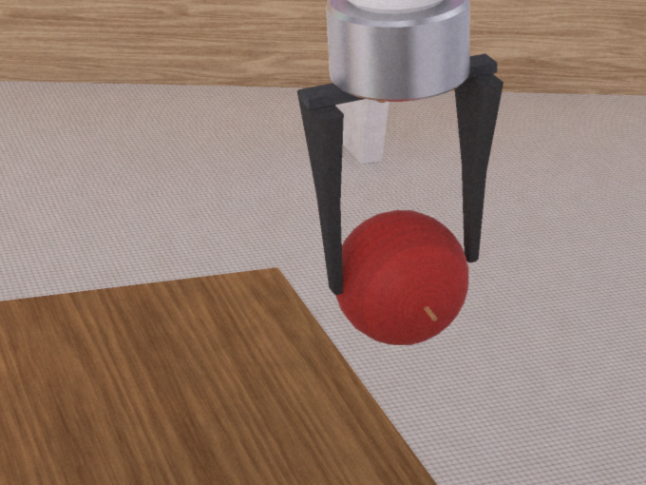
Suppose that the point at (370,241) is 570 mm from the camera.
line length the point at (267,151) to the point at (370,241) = 2416 mm
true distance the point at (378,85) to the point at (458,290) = 111 mm
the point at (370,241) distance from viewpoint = 570 mm
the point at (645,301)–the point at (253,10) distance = 1271 mm
